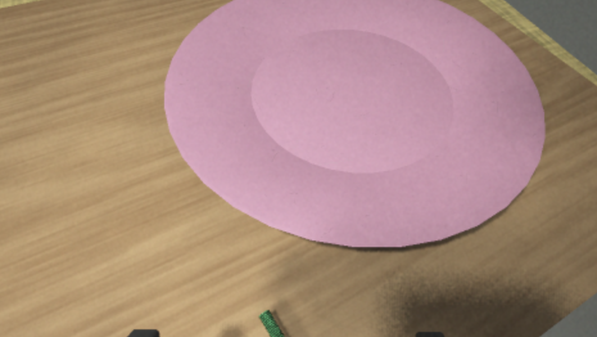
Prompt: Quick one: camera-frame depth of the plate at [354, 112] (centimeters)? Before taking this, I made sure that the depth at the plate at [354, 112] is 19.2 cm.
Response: 19.2

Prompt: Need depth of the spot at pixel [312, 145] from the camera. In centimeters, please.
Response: 17.7

